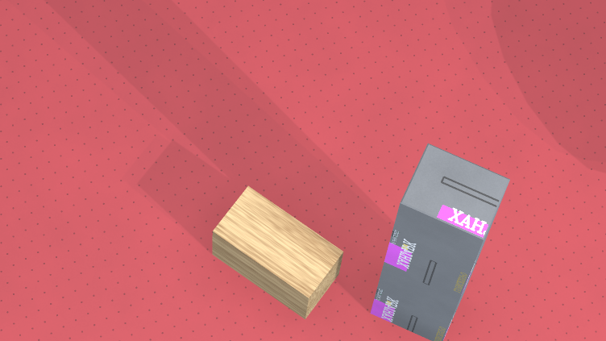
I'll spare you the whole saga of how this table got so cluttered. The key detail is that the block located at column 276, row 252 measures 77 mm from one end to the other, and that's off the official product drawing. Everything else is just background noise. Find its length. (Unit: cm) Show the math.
True size ≈ 7.7 cm (your figure)
Answer: 7.7 cm
